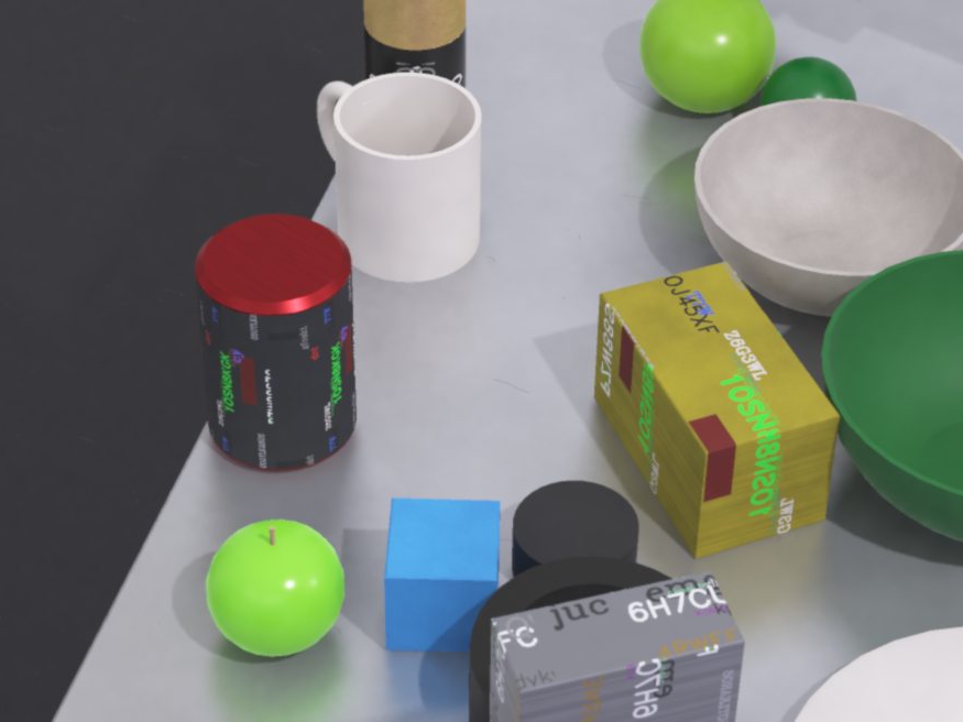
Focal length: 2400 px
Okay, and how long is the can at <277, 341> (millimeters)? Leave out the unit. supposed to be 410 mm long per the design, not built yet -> 126
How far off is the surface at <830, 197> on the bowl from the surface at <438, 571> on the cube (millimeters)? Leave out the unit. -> 391
